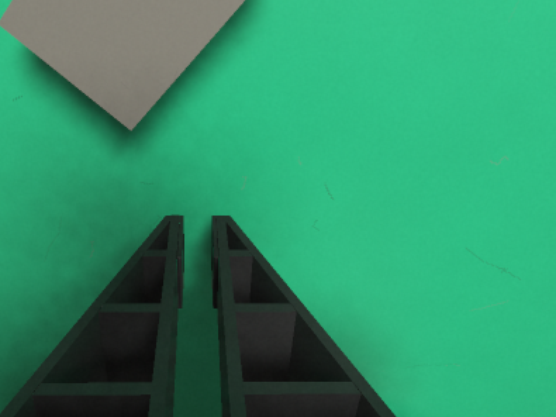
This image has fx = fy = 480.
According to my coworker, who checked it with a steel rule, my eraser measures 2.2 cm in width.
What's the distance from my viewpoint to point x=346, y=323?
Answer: 14 cm
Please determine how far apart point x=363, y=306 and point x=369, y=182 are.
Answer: 4 cm
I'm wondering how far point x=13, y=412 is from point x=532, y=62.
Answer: 12 cm
